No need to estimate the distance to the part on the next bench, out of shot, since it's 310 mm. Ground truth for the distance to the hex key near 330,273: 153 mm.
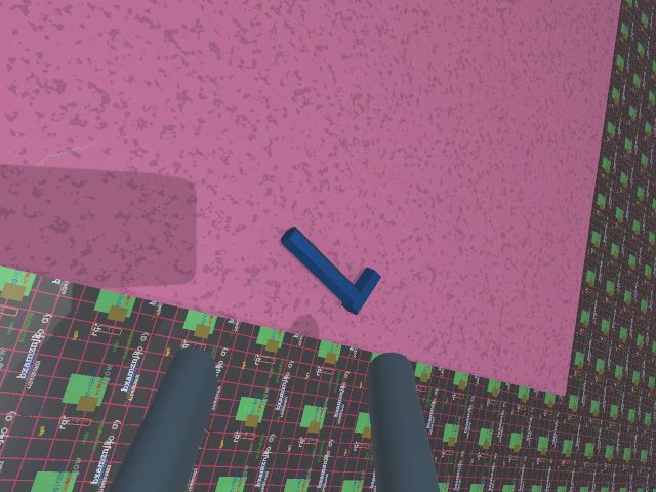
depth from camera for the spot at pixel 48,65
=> approximately 115 mm
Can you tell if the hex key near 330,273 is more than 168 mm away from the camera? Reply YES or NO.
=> NO
